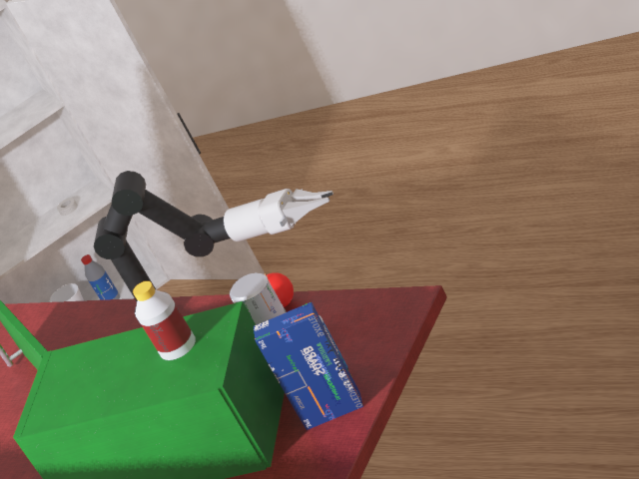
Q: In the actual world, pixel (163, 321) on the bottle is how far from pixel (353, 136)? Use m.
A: 2.55 metres.
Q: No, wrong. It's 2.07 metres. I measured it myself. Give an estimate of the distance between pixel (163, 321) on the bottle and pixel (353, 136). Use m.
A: 2.07 metres.
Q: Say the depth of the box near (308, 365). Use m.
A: 1.9 metres.
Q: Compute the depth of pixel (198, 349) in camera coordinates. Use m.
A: 1.93 metres.
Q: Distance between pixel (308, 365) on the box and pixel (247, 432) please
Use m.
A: 0.11 metres.
